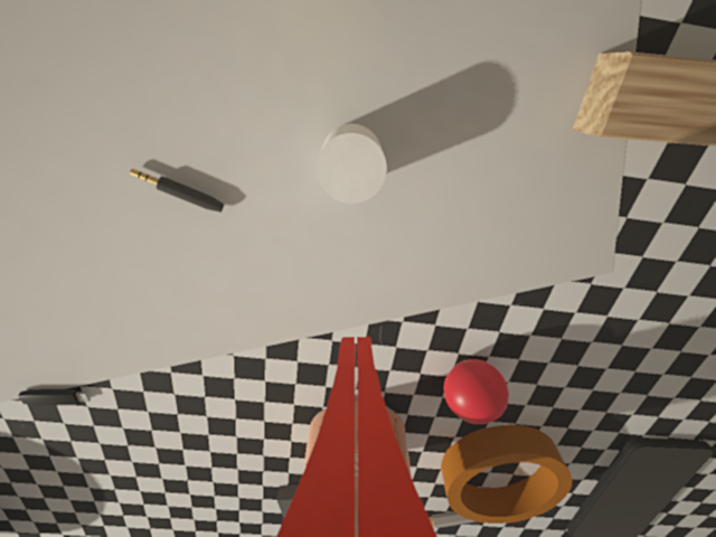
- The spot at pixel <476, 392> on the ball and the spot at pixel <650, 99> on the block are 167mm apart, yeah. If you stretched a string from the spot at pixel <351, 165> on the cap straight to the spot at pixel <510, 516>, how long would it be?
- Roughly 322mm
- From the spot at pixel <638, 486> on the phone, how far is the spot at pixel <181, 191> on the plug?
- Roughly 422mm
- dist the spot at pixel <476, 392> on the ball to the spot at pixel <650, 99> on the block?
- 167mm
